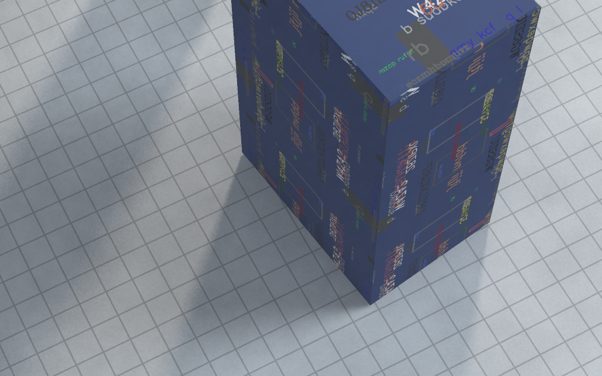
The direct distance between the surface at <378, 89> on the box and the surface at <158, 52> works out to 21 centimetres.
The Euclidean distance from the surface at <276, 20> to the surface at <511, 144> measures 17 centimetres.
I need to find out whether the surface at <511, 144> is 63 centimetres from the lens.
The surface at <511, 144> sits 65 centimetres from the camera.
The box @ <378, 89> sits 48 centimetres from the camera.
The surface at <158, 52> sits 67 centimetres from the camera.
